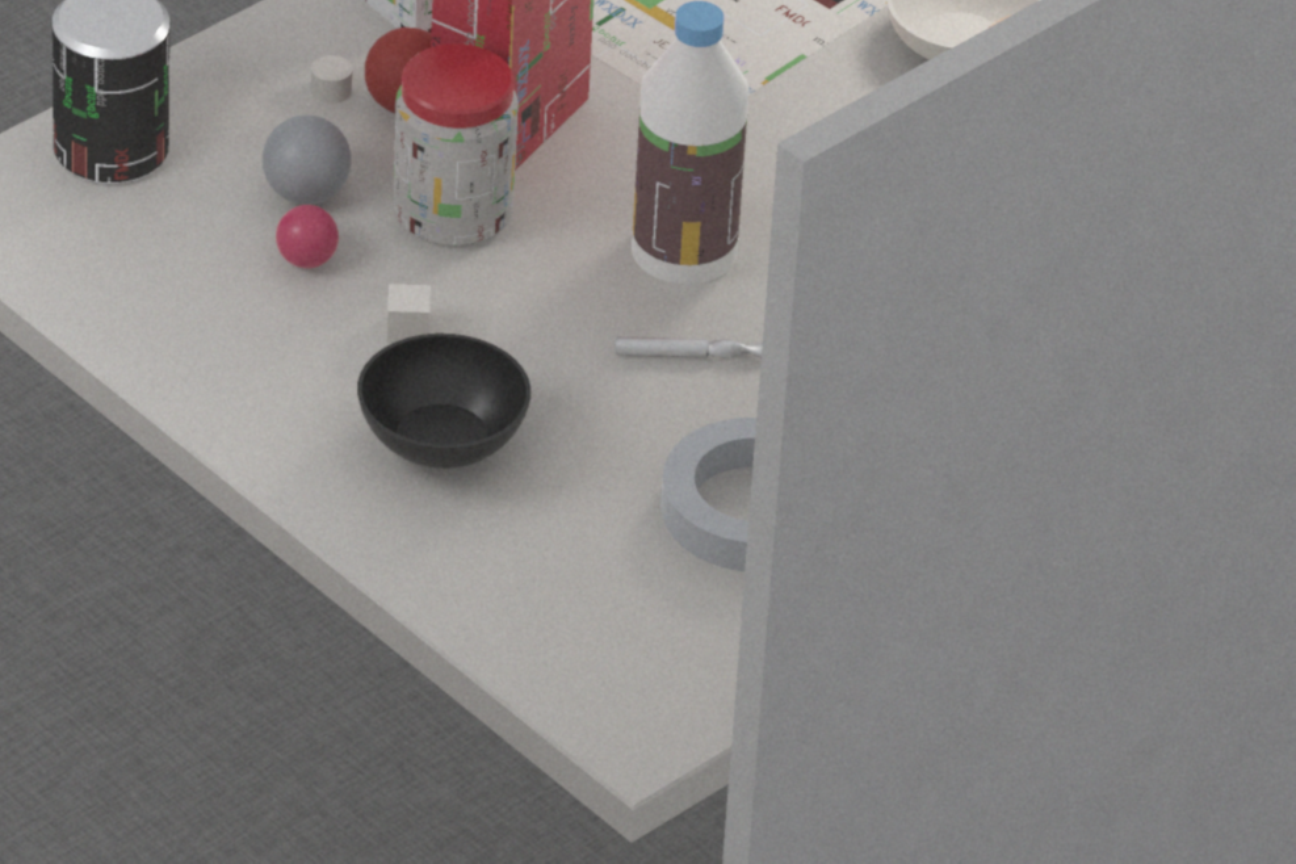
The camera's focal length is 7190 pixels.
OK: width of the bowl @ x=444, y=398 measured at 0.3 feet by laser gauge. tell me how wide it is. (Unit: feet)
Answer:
0.3 feet
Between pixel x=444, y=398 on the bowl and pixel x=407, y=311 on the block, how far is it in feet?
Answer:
0.2 feet
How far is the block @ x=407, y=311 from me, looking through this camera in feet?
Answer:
12.8 feet
